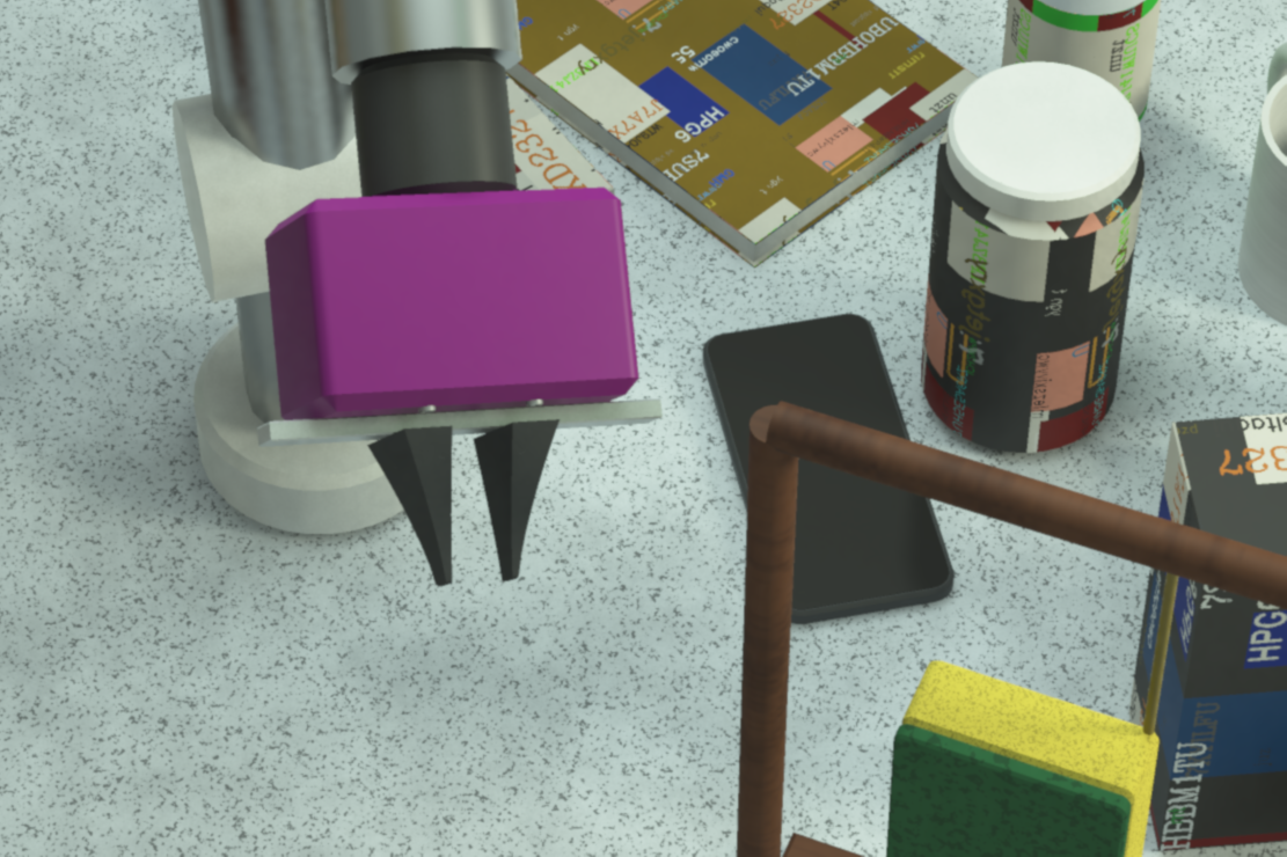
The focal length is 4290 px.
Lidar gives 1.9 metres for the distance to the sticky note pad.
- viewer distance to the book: 1.79 metres
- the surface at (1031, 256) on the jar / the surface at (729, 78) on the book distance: 0.25 metres
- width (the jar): 0.08 metres
